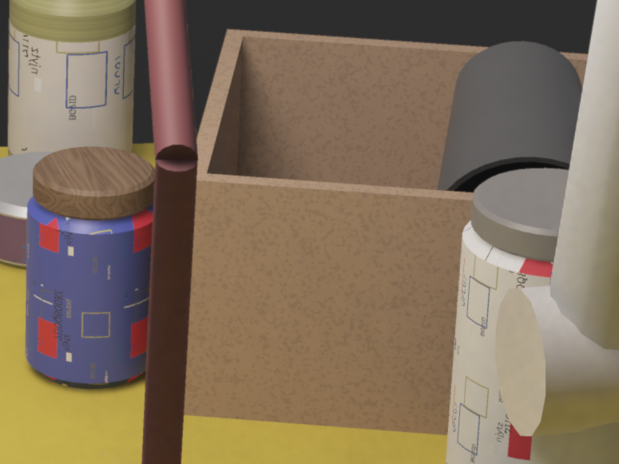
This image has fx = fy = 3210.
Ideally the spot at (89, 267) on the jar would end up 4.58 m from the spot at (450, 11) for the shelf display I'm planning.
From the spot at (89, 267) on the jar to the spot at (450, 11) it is 3.31 m.
